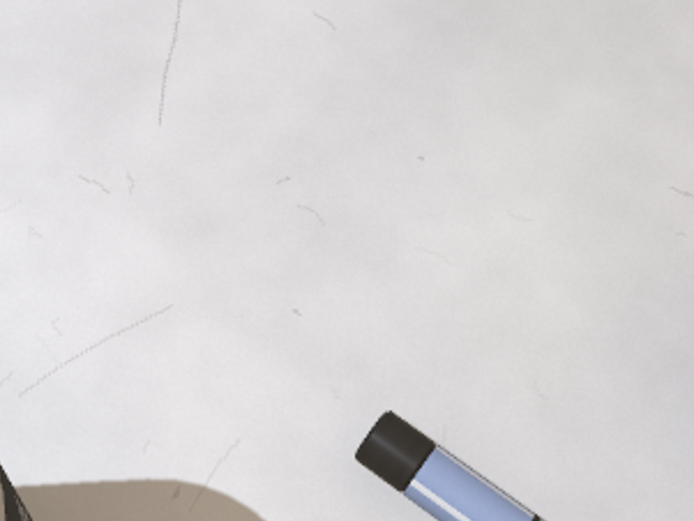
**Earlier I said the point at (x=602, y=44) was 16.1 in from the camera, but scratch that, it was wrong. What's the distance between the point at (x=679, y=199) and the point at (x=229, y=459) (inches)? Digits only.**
5.6

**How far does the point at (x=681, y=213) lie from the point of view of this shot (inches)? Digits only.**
14.4

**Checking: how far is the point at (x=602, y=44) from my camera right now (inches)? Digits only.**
15.2

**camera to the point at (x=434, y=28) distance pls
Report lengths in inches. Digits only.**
15.1

